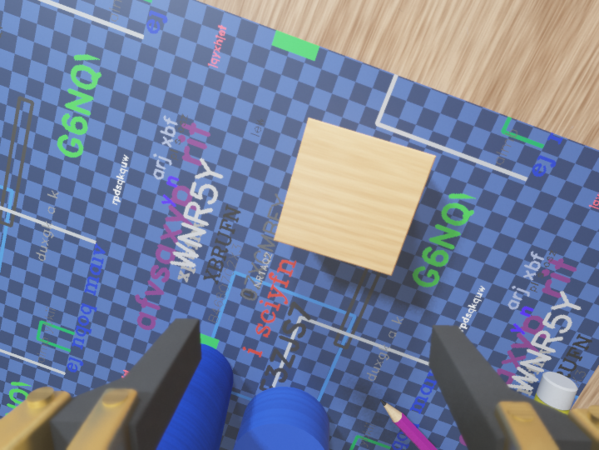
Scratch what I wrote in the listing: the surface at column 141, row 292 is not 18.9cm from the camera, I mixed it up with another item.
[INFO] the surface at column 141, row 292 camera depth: 23.4cm
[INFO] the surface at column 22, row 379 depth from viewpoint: 25.5cm
